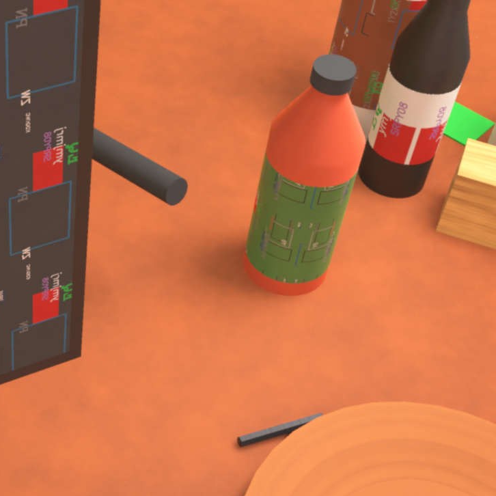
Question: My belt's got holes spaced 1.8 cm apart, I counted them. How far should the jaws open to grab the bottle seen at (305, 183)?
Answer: 6.8 cm

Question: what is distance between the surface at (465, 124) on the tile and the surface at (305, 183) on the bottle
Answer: 32.5 cm

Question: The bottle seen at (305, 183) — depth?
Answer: 79.5 cm

